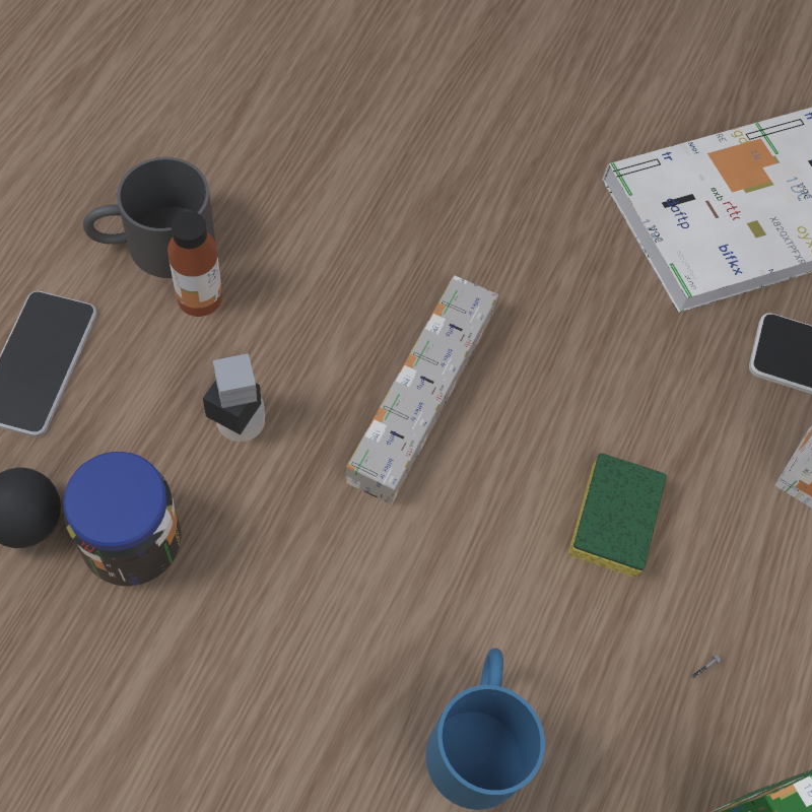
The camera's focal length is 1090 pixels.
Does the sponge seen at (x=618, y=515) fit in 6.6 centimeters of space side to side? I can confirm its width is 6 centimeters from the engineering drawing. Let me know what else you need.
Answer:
Yes.
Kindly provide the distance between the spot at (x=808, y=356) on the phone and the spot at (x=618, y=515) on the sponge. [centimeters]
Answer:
25.6
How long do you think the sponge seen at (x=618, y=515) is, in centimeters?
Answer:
9.4
